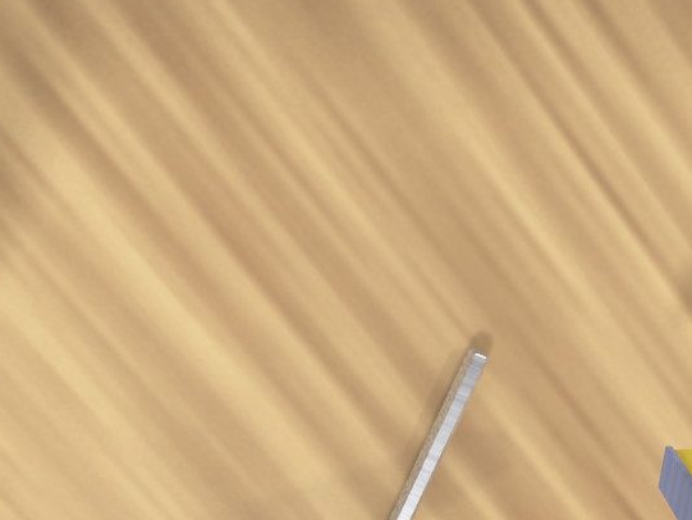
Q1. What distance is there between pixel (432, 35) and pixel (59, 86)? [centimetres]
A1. 4.9

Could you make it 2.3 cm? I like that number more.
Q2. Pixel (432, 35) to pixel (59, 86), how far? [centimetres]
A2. 4.9

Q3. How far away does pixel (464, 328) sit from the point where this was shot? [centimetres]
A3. 10.2

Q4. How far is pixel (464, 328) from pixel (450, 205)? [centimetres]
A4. 1.7

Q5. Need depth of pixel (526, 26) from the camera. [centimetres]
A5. 9.4

